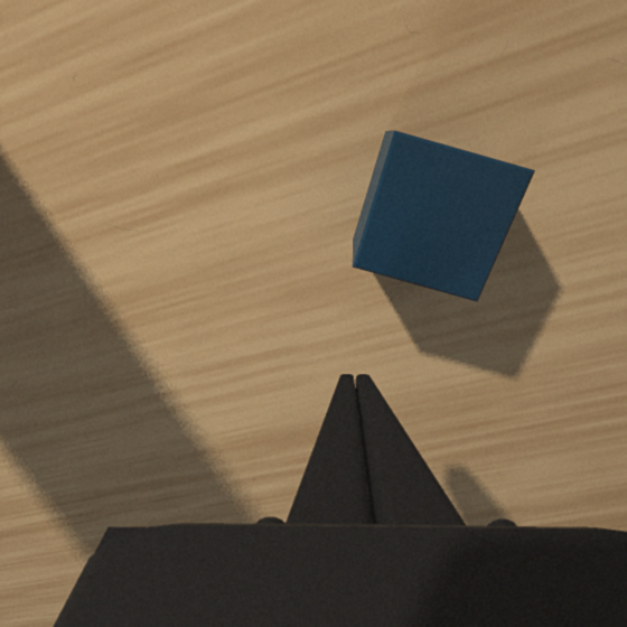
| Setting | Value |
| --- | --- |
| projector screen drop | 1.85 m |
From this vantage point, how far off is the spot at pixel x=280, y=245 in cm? 17.6
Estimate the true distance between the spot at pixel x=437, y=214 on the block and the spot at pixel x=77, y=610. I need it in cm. 11.7
